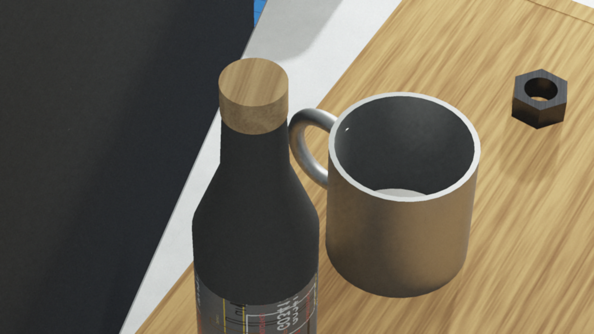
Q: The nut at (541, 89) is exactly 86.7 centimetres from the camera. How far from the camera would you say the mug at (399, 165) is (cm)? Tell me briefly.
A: 80.8 centimetres.
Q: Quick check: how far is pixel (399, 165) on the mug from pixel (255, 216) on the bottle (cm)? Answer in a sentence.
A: I get 19.7 centimetres.
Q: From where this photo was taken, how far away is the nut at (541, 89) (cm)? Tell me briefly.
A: Using the given value, 86.7 centimetres.
